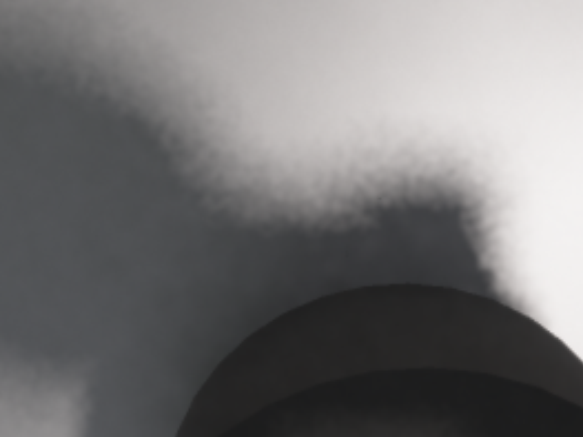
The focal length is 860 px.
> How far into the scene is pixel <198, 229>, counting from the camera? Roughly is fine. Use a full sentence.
Pixel <198, 229> has a depth from the camera of 20 cm.
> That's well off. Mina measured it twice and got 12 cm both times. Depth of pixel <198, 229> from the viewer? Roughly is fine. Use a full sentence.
Relative to the camera, pixel <198, 229> sits at a depth of 12 cm.
